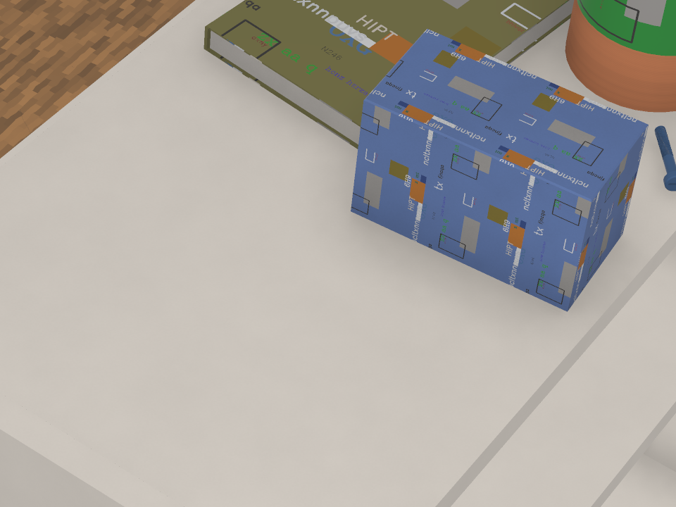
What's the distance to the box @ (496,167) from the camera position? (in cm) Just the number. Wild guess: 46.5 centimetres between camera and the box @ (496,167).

110.5

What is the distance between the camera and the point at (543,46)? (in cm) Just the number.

127.9

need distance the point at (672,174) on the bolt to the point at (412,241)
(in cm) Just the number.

14.3

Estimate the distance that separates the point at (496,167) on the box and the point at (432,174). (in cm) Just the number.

3.9

